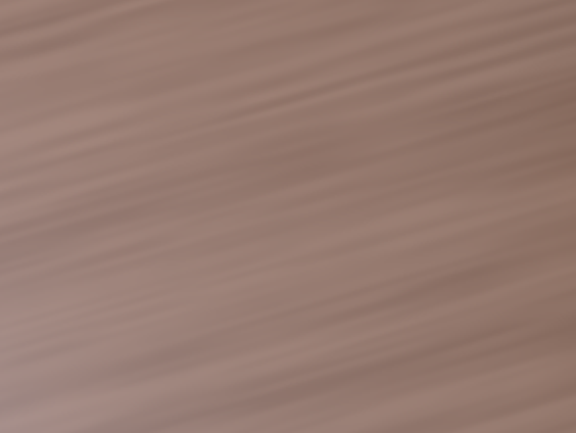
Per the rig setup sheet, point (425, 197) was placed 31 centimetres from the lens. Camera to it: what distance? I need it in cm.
31 centimetres

